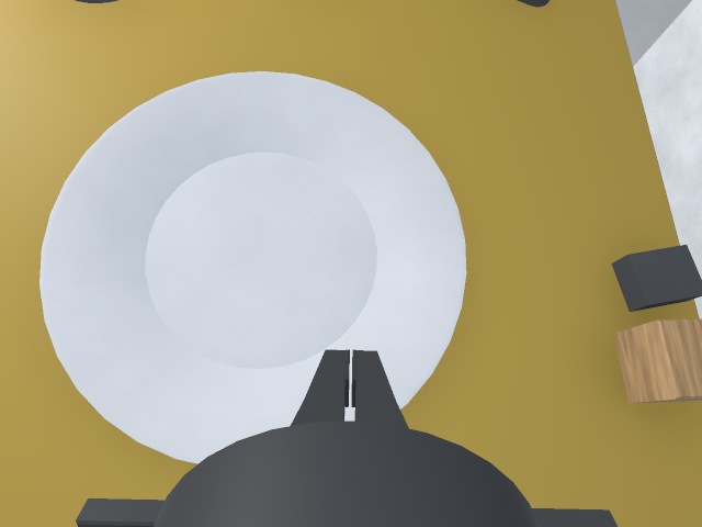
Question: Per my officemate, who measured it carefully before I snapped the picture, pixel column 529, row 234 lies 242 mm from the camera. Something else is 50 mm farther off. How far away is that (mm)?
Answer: 292

